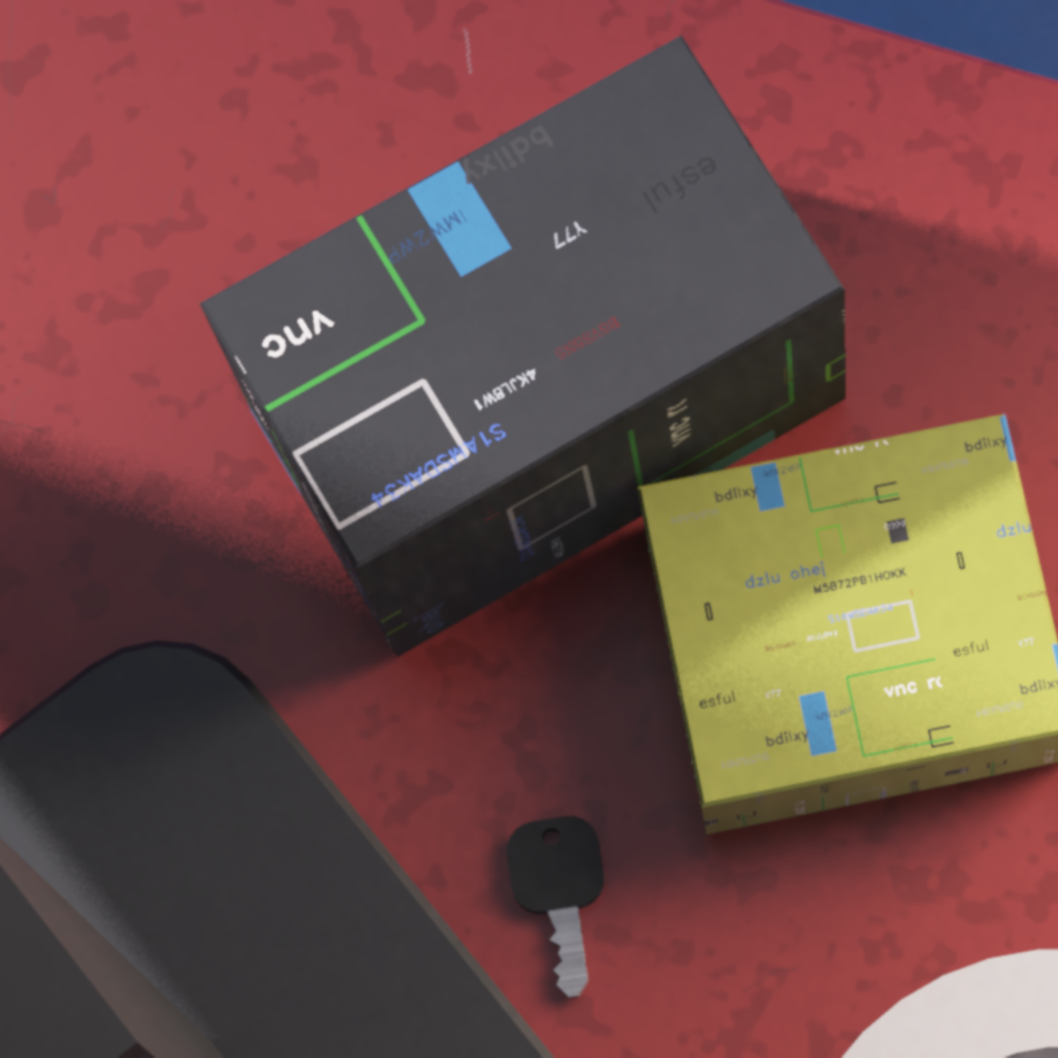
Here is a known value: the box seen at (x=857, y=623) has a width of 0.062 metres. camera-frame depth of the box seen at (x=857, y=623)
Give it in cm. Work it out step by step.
Physical size = 6.2 cm (given)
Edge pixels: (672, 660), (1043, 584)
Size in pixels = √((1043 - 672)² + (660 - 584)²) = 379 px
Focal length ≈ 3930 px
Depth = focal length × physical size / size in pixels = 3930 × 6.2 / 379 = 64.3 cm
